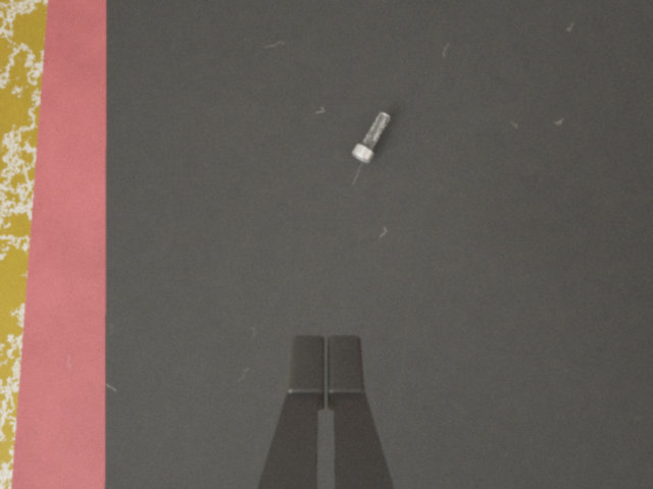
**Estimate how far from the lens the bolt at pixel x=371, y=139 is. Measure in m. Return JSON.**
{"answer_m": 0.202}

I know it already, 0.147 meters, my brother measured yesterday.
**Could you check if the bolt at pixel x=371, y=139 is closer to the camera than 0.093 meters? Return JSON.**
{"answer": false}

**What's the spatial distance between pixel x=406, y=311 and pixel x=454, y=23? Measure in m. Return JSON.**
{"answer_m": 0.1}

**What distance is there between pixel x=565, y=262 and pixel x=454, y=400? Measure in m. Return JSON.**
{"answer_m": 0.056}

